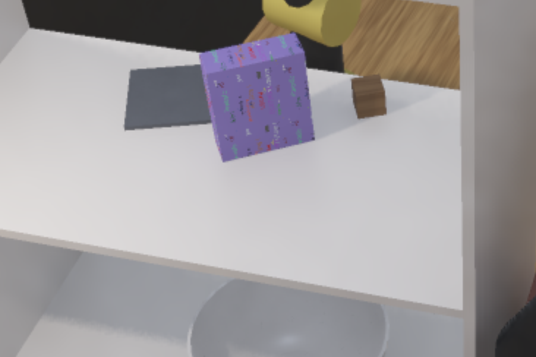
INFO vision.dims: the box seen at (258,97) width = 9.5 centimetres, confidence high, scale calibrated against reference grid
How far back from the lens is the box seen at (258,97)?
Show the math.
Actual span ≈ 9.5 cm (given)
Edges: (209, 108), (308, 86)
Span in the image = √((308 - 209)² + (108 - 86)²) = 101 px
Focal length ≈ 1280 px
Distance from the camera = focal length · actual span / span in the image = 1280 · 9.5 / 101 = 120.4 cm
